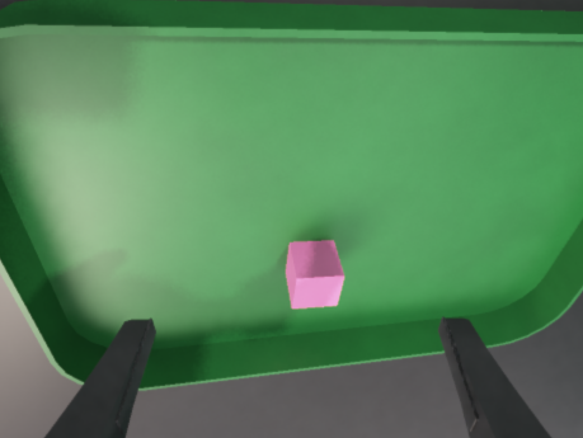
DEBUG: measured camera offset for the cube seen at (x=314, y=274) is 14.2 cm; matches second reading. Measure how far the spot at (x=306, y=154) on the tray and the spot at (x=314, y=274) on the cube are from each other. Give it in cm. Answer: 4.1
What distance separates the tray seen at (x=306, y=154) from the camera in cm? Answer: 12.6
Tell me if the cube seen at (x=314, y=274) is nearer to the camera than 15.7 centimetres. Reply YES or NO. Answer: YES
